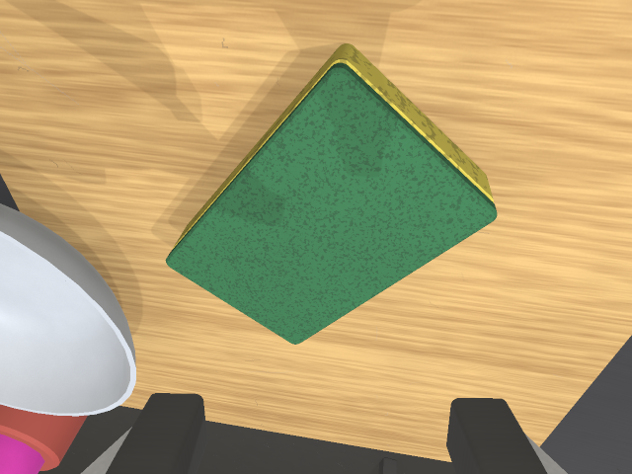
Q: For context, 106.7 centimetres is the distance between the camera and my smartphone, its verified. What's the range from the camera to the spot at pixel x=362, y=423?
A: 29.2 centimetres
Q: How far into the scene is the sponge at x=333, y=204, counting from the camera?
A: 14.8 centimetres
